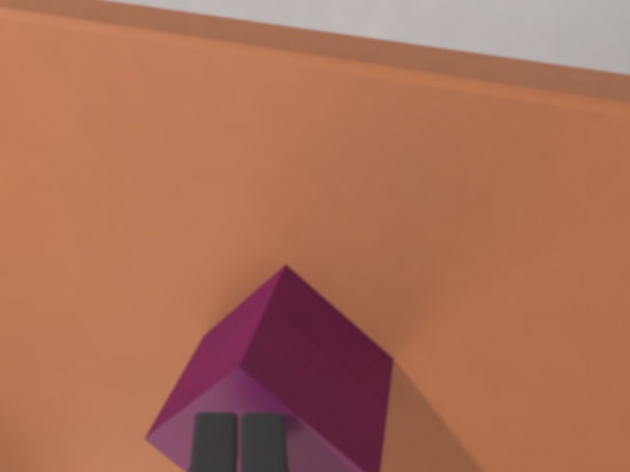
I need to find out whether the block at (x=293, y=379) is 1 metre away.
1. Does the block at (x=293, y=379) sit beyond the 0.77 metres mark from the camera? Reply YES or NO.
NO
